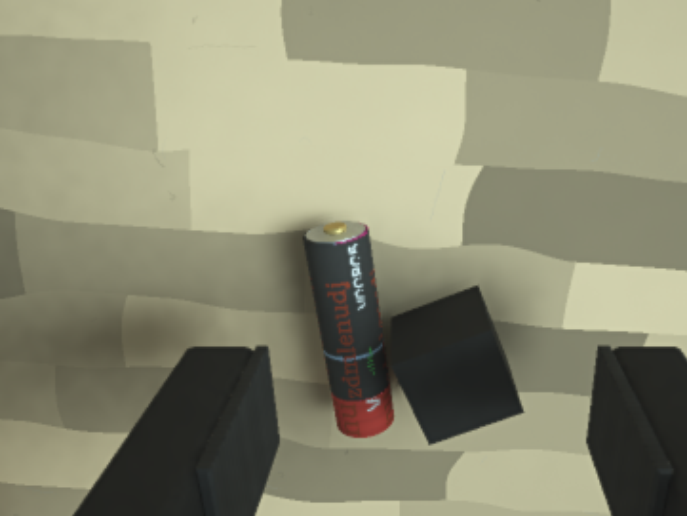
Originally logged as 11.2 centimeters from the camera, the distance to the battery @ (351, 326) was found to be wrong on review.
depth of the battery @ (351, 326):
13.9 centimeters
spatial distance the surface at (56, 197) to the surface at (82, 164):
1 centimeter
